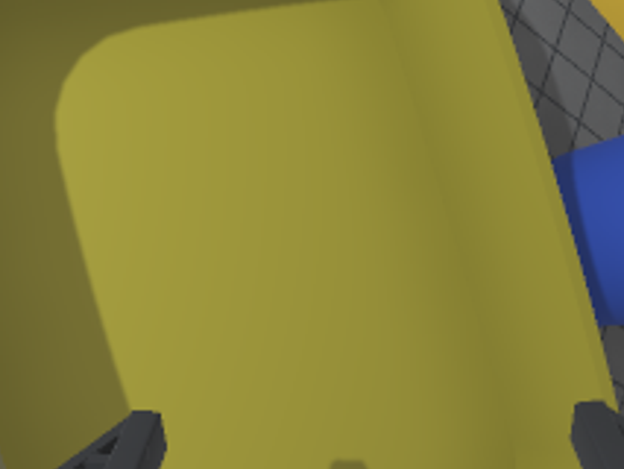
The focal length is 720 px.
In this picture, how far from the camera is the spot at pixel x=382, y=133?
Depth: 25.8 cm.
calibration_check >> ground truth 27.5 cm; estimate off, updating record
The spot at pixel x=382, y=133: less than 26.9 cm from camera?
No
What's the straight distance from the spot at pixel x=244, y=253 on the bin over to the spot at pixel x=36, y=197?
I get 7.4 cm.
